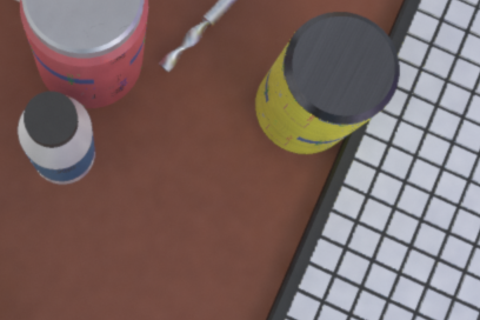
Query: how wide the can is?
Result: 6.1 cm
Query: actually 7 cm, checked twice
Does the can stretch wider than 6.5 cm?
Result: Yes
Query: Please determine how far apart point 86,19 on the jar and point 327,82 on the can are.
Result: 16.3 cm
